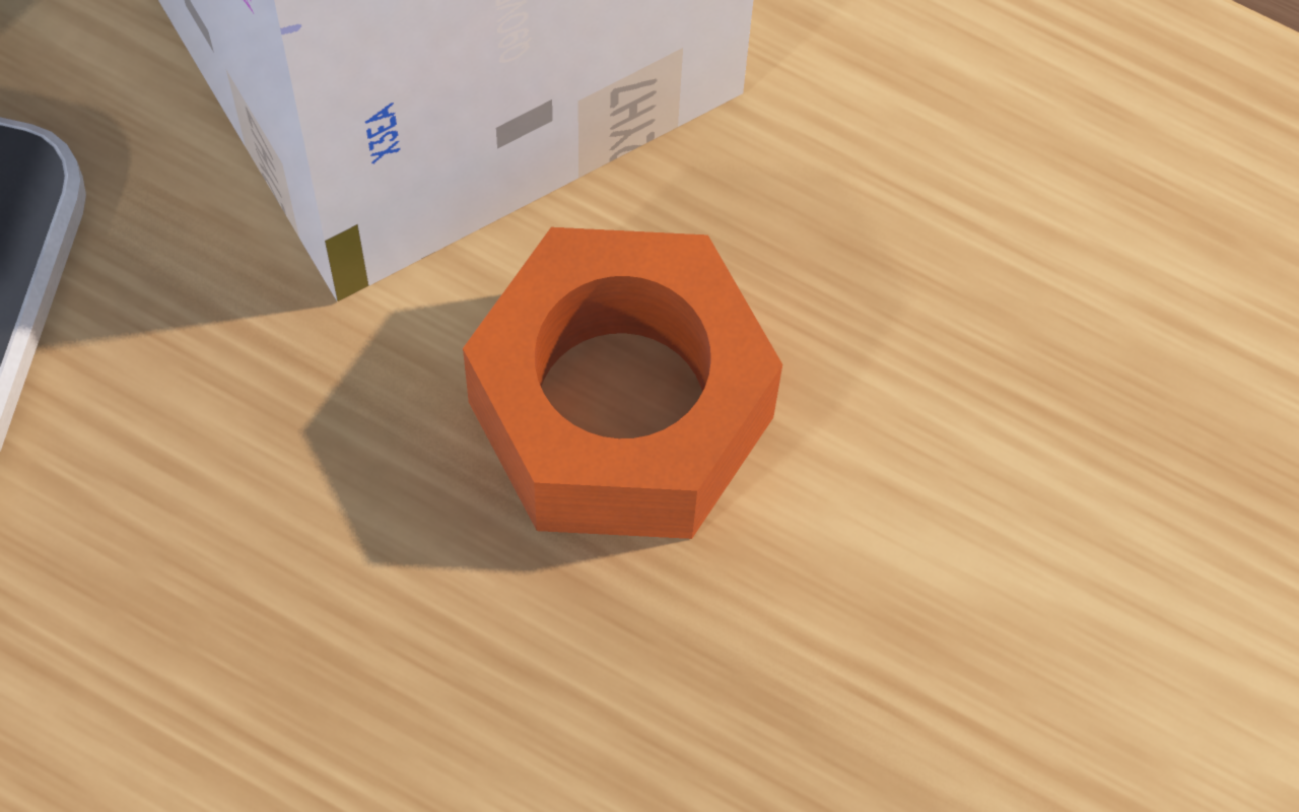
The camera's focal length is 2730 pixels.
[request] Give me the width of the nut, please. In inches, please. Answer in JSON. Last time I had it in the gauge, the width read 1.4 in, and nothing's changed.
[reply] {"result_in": 1.4}
